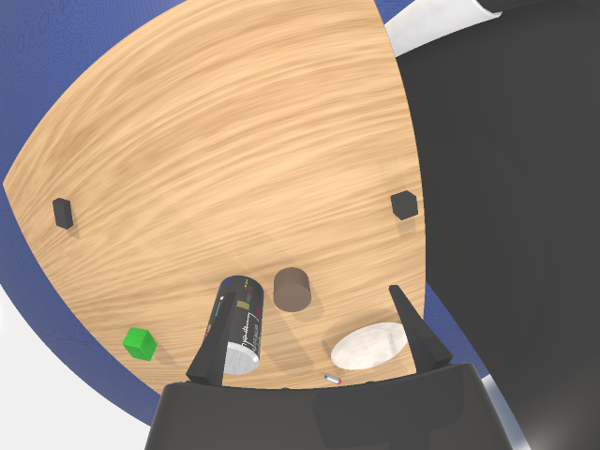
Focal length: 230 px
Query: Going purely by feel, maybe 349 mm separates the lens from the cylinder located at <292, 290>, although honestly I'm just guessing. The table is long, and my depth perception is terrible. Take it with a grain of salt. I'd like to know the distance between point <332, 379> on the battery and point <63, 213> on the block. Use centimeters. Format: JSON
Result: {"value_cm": 60.7}
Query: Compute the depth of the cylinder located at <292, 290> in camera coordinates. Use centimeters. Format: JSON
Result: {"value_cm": 28.1}
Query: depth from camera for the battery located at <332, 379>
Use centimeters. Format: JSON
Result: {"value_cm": 43.7}
